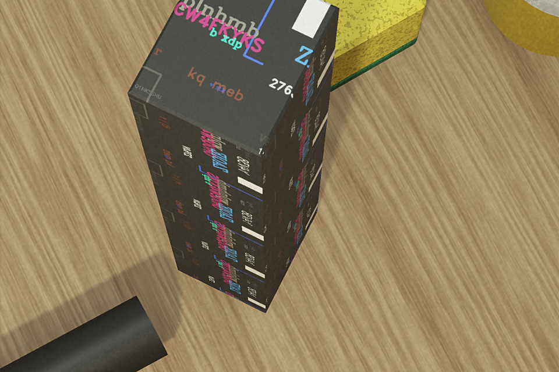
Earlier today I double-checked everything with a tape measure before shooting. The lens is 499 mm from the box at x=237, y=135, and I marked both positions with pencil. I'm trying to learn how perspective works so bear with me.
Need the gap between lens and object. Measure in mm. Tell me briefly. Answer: The depth of the box at x=237, y=135 is 499 mm.
